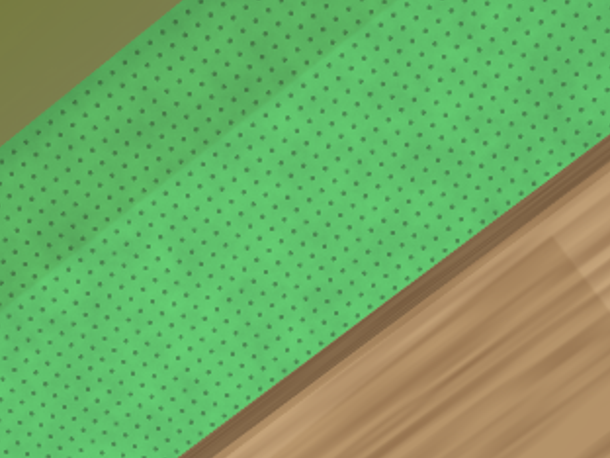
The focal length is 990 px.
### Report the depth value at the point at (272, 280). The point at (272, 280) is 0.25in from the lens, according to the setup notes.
That 0.25in doesn't fit this picture. I'd estimate 47.9in.

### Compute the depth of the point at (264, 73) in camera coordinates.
Around 46.9in.

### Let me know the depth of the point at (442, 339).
Around 12.8in.

